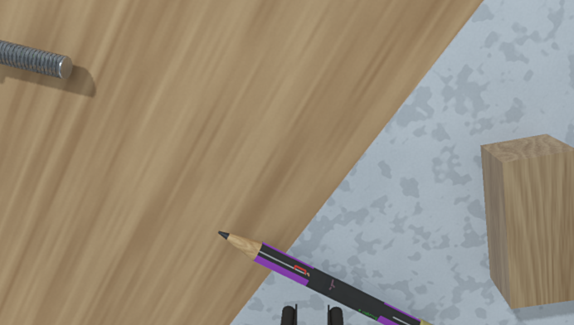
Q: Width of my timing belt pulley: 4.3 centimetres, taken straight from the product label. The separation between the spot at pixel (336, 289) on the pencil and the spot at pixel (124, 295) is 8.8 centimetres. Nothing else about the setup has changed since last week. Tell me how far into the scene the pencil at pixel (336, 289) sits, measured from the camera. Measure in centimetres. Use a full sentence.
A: The pencil at pixel (336, 289) sits 16.6 centimetres from the camera.
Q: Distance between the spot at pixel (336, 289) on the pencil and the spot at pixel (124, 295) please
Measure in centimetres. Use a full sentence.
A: The Euclidean distance from the spot at pixel (336, 289) on the pencil to the spot at pixel (124, 295) measures 8.8 centimetres.
